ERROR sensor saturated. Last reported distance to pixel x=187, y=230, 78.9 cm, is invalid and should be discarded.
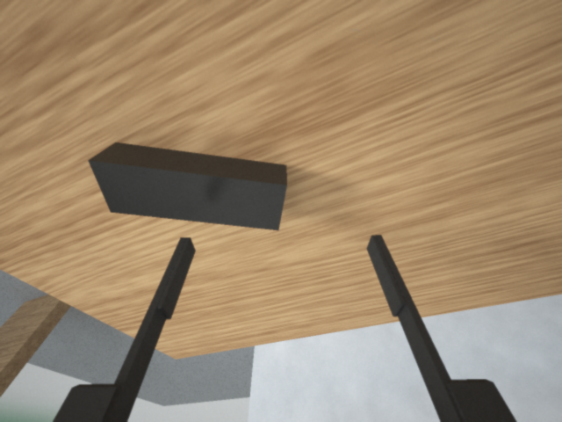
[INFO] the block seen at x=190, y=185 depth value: 11.8 cm.
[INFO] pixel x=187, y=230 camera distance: 17.1 cm.
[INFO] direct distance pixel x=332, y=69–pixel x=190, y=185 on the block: 9 cm.
